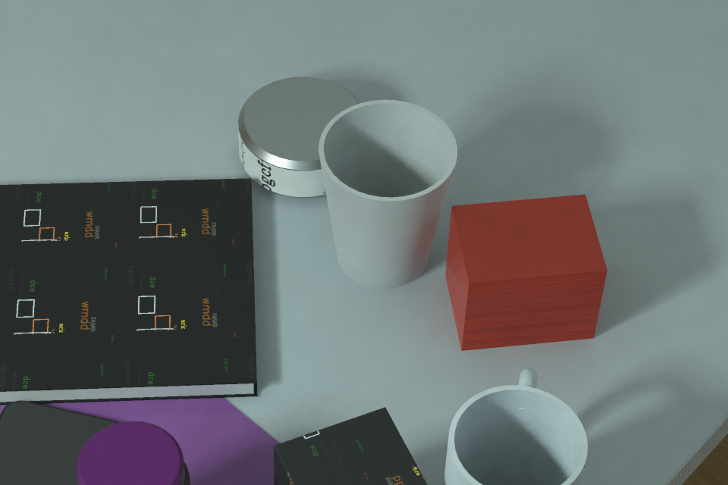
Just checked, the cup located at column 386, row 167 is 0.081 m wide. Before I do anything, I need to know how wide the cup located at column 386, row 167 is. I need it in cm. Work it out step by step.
True size ≈ 8.1 cm (given)
There's nothing to calculate: the width is 8.1 cm.
